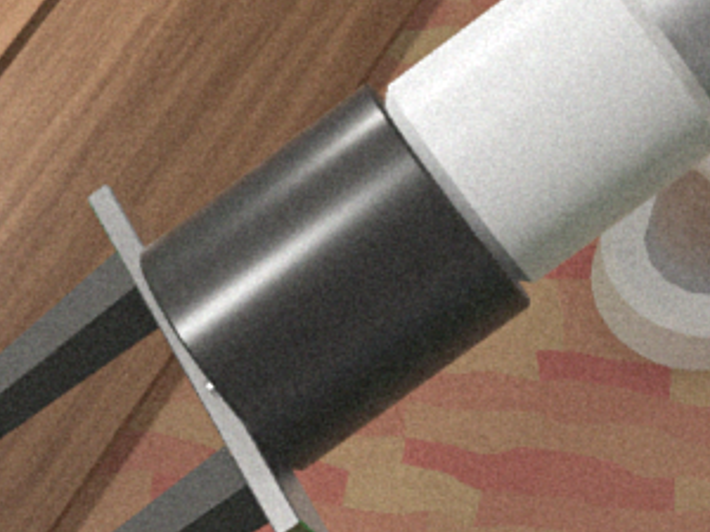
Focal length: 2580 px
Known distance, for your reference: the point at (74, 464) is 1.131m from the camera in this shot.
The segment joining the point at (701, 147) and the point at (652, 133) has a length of 0.017m.
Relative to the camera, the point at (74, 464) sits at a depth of 1.131m.
